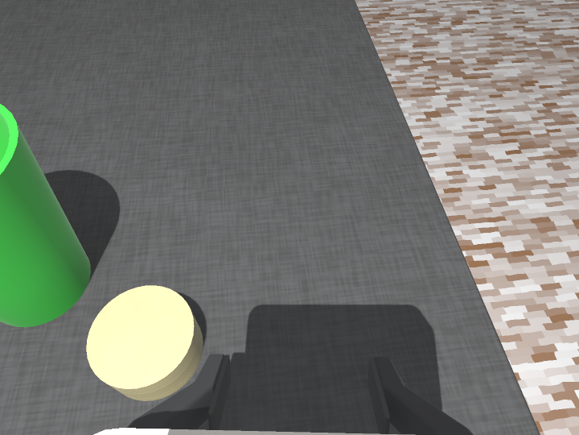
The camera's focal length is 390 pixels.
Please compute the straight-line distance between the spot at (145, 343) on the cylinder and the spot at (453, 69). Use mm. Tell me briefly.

They're about 1653mm apart.

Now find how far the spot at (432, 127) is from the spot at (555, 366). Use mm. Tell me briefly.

About 793mm, straight-line.

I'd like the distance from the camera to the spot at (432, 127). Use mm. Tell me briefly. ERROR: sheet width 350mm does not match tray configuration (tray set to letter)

It's about 1337mm away.

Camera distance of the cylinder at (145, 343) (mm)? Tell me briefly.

Looks like 175mm.

